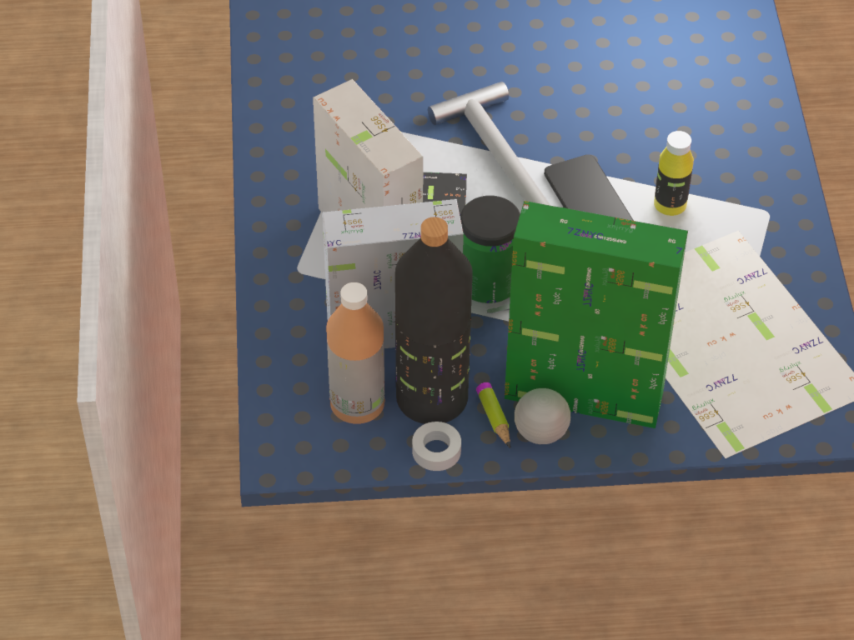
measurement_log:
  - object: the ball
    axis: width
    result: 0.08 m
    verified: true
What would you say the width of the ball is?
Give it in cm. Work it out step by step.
True span = 8.0 cm (as stated)
Answer: 8.0 cm
